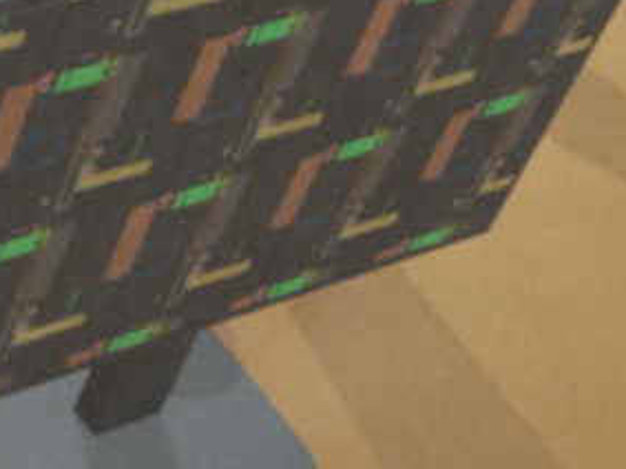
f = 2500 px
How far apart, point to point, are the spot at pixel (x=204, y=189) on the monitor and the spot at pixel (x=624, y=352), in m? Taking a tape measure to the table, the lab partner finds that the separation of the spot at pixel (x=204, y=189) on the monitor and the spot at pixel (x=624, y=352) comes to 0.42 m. 0.42 m.
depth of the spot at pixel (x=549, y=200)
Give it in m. About 1.54 m.
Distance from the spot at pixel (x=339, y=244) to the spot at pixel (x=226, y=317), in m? About 0.07 m.
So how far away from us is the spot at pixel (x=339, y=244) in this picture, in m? About 1.26 m.
